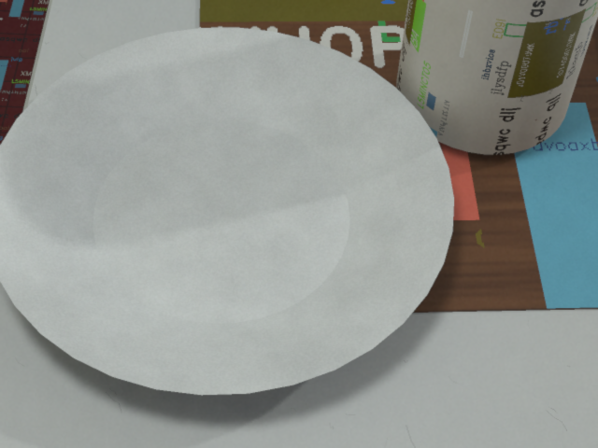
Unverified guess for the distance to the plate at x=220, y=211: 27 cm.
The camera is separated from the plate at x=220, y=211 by 44 cm.
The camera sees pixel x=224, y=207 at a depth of 44 cm.
